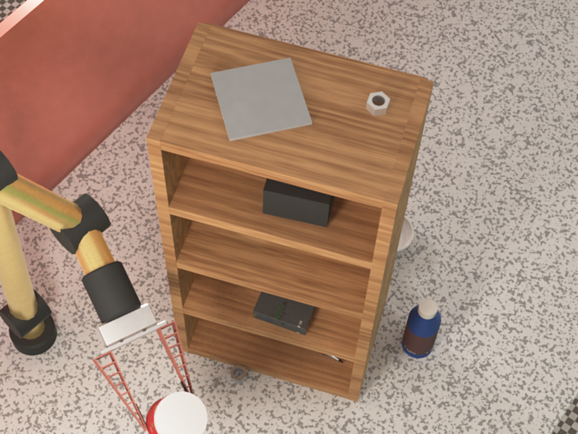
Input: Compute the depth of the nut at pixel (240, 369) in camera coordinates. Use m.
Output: 1.86m.
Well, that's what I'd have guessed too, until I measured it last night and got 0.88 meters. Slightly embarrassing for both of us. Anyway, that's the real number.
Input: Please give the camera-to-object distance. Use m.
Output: 0.88m.
